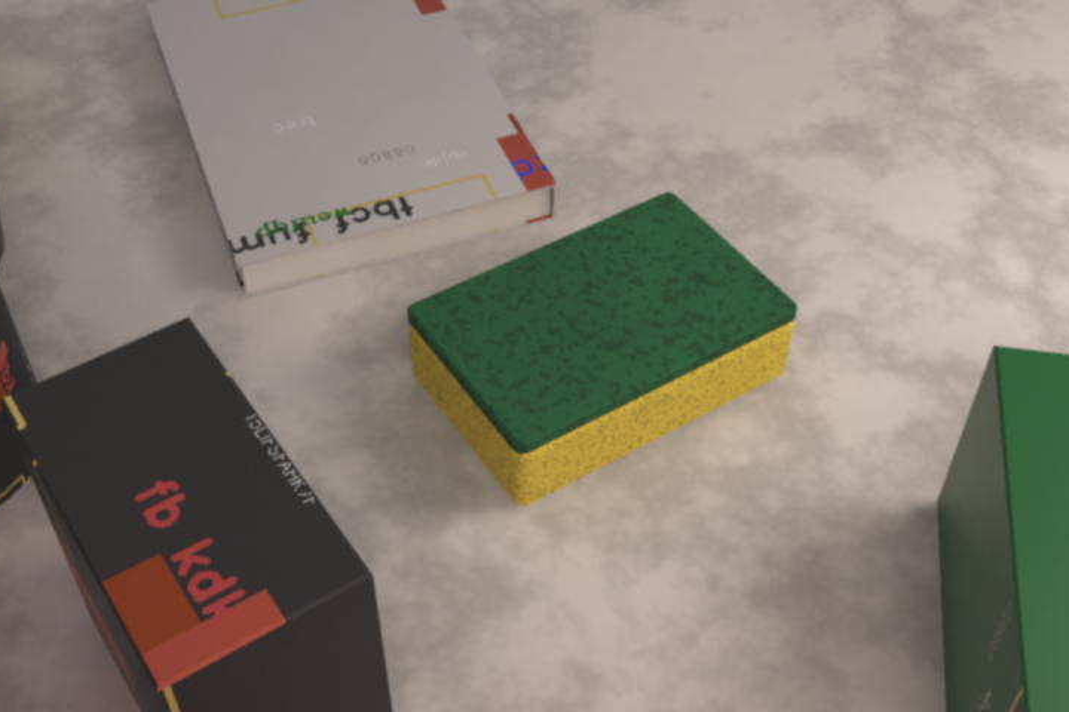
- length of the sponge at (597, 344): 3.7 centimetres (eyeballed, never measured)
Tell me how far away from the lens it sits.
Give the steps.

True size ≈ 11.0 cm
Endpoints: (446, 416), (749, 261)
Size in pixels = √((749 - 446)² + (416 - 261)²) = 340 px
Focal length ≈ 1370 px
Depth = focal length · true size / size in pixels = 1370 · 11.0 / 340 = 44.3 cm
